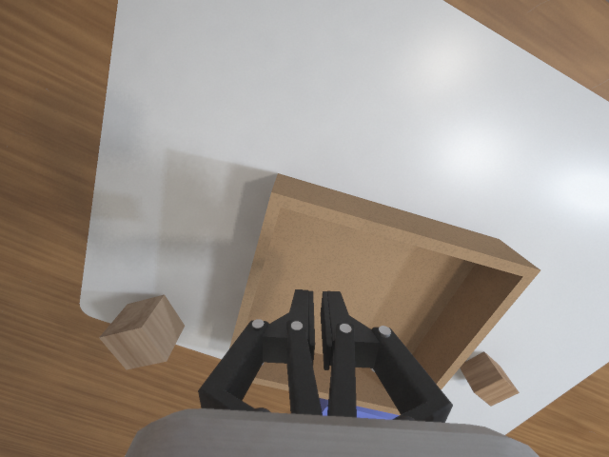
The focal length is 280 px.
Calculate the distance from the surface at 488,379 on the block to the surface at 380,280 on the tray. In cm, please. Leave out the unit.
12.6
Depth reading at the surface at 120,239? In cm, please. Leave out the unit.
19.8
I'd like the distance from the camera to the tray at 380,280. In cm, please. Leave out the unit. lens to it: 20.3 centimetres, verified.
20.3
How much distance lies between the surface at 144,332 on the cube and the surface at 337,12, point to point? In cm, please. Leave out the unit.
22.1
